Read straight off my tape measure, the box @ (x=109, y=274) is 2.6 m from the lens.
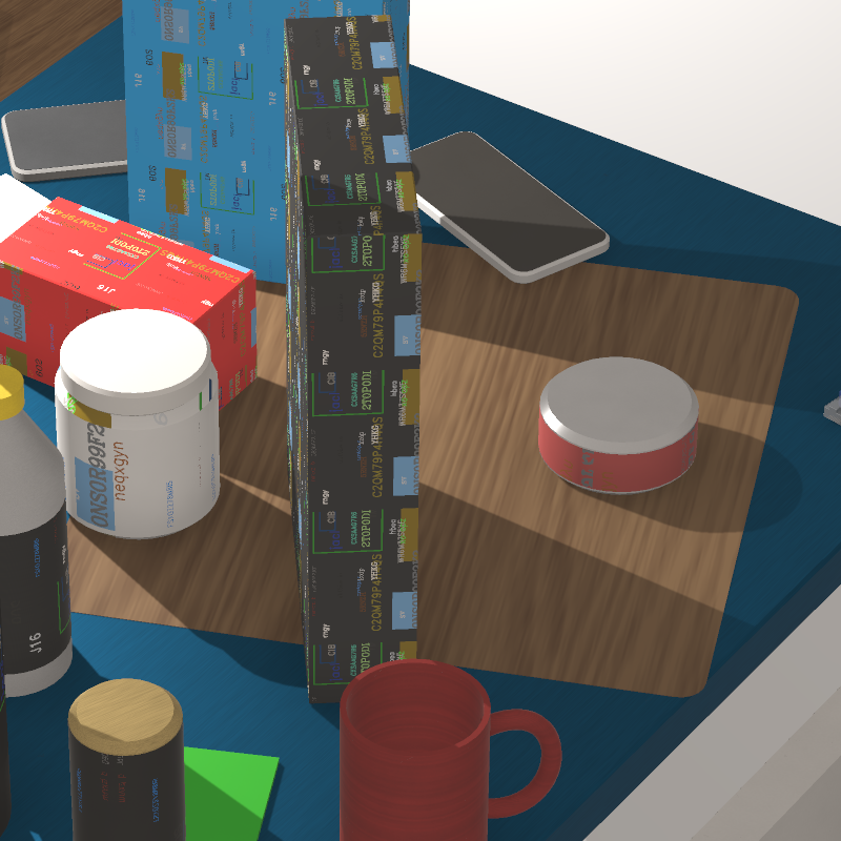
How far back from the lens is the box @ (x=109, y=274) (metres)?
The stated value is 2.6 m.
